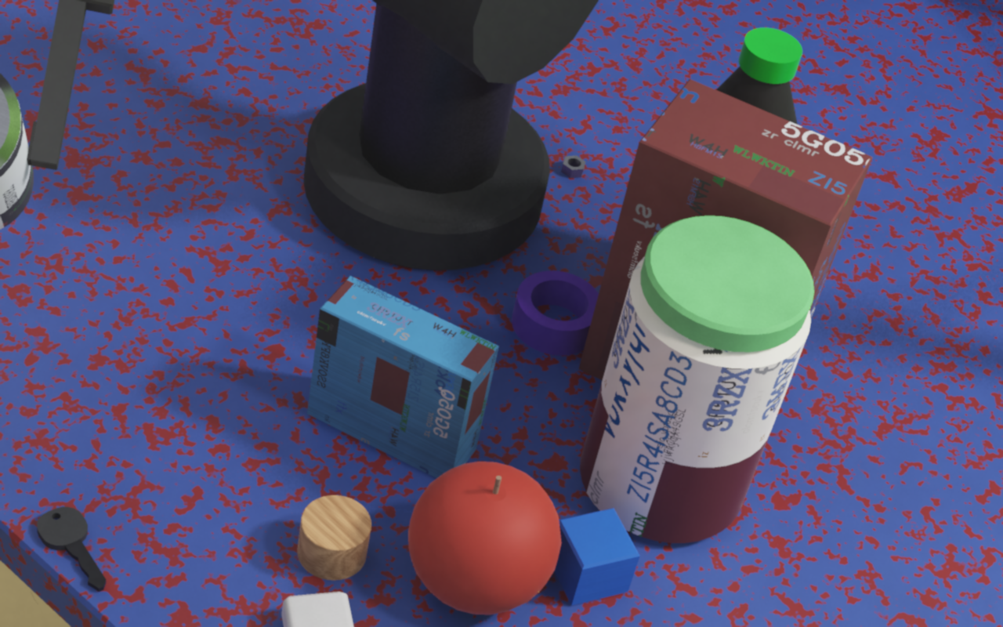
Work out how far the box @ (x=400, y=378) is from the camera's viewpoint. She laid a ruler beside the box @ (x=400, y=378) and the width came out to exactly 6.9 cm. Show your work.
Actual span ≈ 6.9 cm (as stated)
Edge pixels: (315, 340), (482, 418)
Apparent span = sqrt((482 - 315)^2 + (418 - 340)^2) = 184 px
Focal length ≈ 1800 px
Distance = focal length * actual span / apparent span = 1800 * 6.9 / 184 = 67.5 cm
